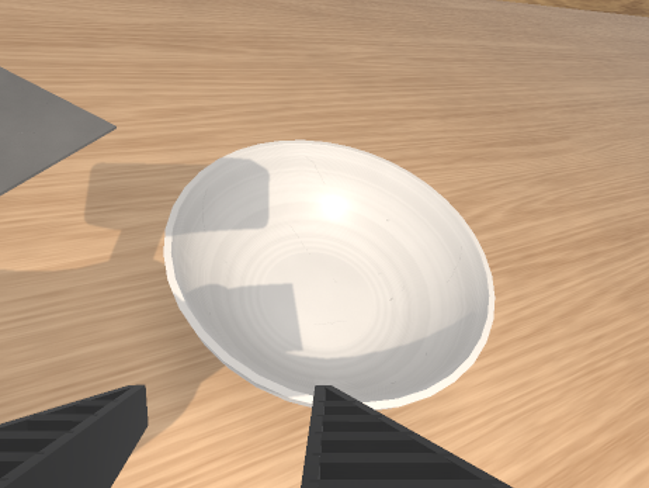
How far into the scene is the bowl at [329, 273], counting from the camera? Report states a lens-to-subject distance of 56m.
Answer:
56m can't be right. It looks like about 0.252m.
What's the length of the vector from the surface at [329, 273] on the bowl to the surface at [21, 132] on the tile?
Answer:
0.219m
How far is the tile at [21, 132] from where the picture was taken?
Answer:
0.272m
